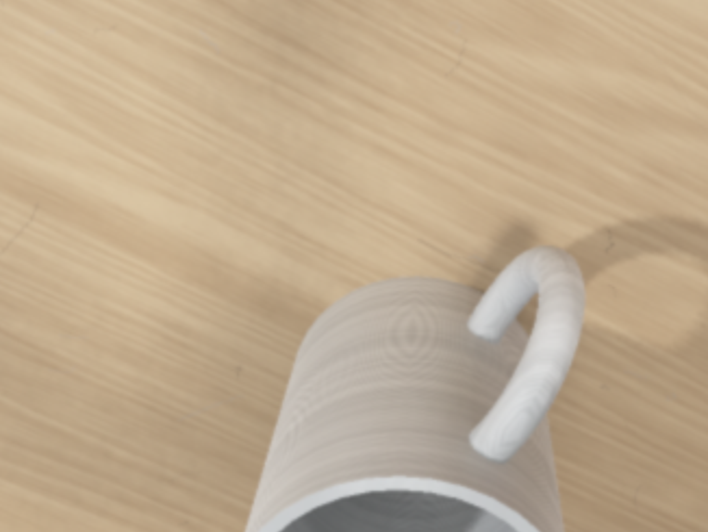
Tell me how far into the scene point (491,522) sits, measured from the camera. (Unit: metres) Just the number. 0.28
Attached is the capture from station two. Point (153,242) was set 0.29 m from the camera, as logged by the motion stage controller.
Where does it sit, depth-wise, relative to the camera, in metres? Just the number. 0.29
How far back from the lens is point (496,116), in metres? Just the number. 0.27
